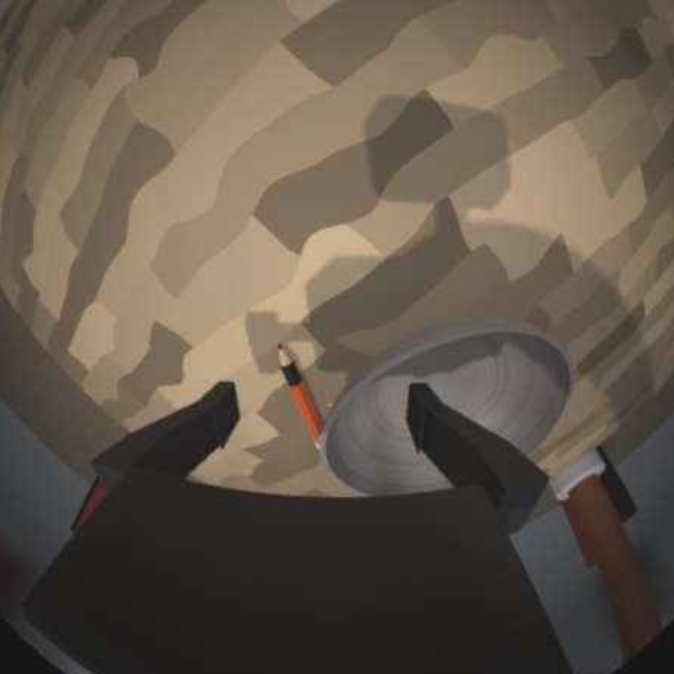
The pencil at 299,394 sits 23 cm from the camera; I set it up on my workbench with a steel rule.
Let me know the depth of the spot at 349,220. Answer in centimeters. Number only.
17
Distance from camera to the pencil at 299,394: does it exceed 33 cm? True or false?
False
